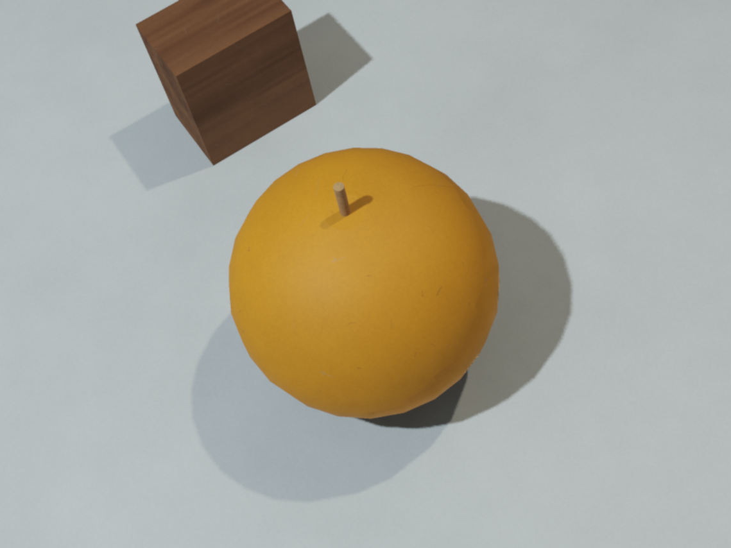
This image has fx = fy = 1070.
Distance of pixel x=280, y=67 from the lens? 33.1 cm
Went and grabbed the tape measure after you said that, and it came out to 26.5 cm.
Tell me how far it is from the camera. 26.5 cm
